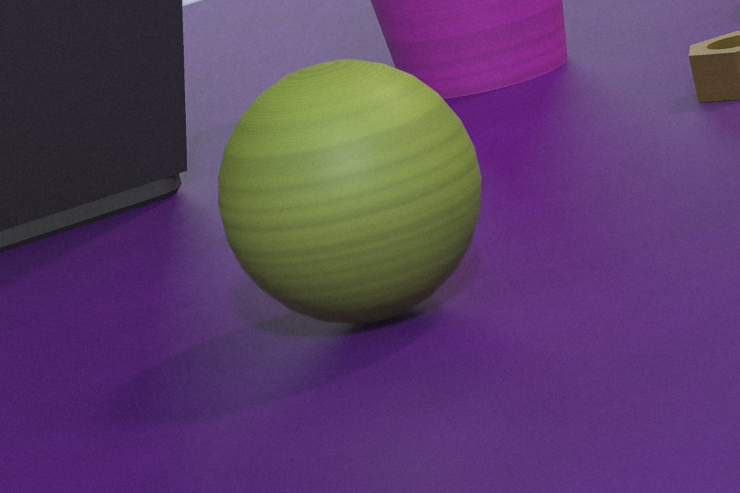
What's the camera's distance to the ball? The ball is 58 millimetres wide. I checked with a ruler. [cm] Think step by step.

Physical size = 5.8 cm (given)
Edge pixels: (218, 191), (480, 191)
Size in pixels = 480 − 218 = 262 px
Focal length ≈ 2190 px
Distance from the camera = focal length × physical size / size in pixels = 2190 × 5.8 / 262 = 48.5 cm
